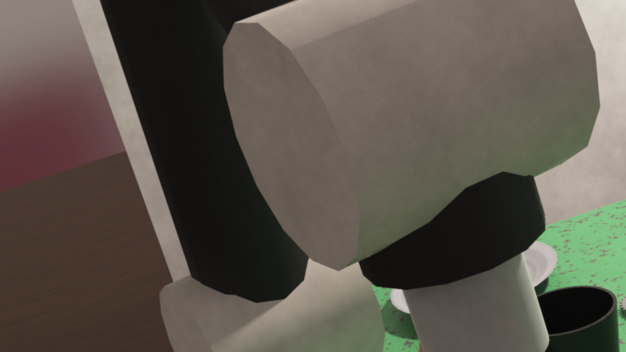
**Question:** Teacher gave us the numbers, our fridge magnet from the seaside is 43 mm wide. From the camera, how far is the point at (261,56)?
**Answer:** roughly 464 mm

